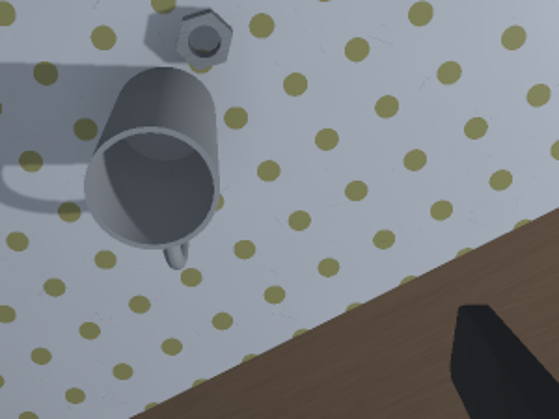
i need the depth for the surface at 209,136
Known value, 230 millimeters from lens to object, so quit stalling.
230 millimeters
